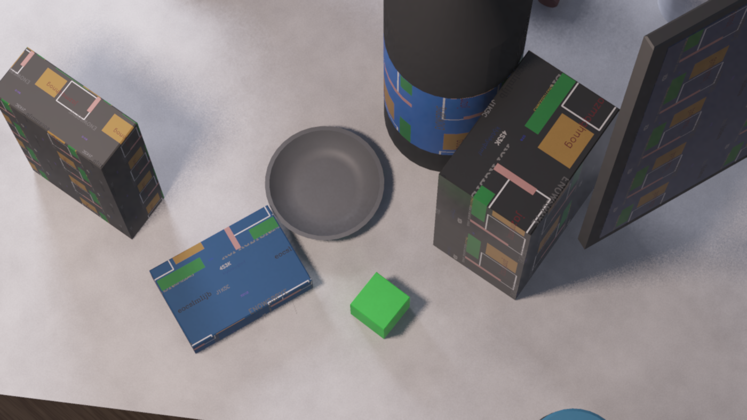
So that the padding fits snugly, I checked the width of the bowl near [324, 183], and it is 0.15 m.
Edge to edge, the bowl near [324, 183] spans 0.15 m.
